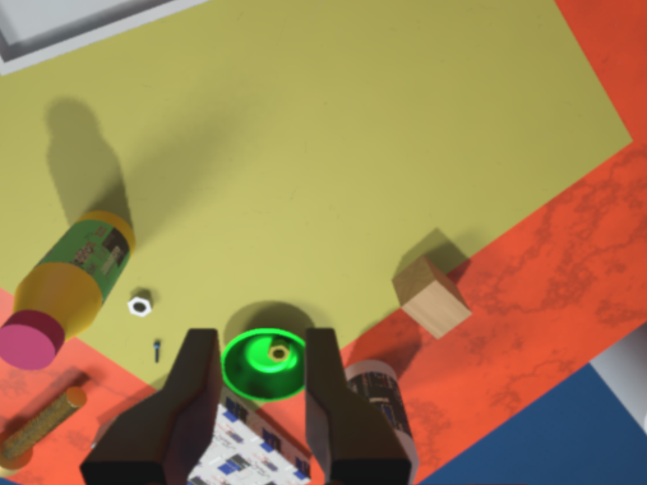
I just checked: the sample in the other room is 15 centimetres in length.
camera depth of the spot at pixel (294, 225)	35.2 centimetres.
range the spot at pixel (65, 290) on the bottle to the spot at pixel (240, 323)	15.5 centimetres.
